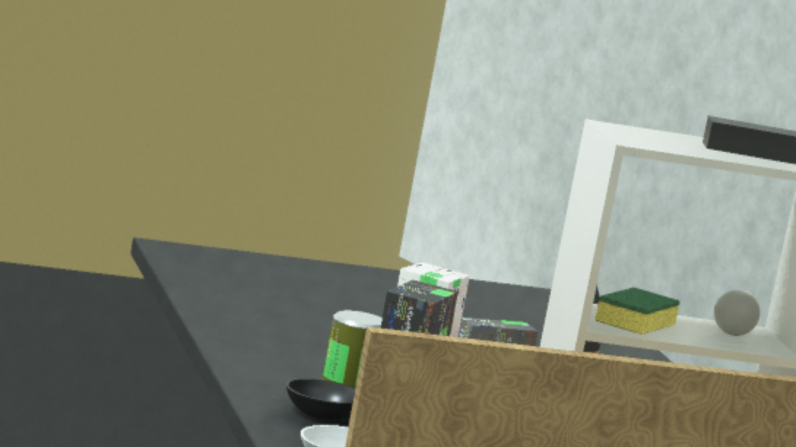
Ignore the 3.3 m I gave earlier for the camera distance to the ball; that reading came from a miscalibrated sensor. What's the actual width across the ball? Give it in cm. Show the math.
Depth ≈ 346.9 cm
Endpoints: (714, 312), (760, 312)
Apparent size = 760 - 714 = 46 px
Focal length ≈ 2860 px
Actual size = depth × apparent size / focal length = 346.9 × 46 / 2860 = 5.6 cm
